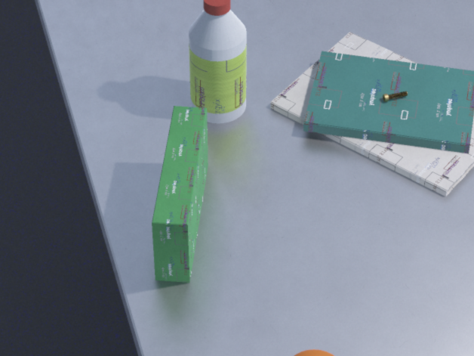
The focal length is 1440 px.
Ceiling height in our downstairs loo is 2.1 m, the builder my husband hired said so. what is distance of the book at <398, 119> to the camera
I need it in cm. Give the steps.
True size ≈ 18.7 cm
Endpoints: (312, 91), (473, 112)
Size in the image = √((473 - 312)² + (112 - 91)²) = 162 px
Depth = focal length × true size / size in the image = 1440 × 18.7 / 162 = 166.2 cm
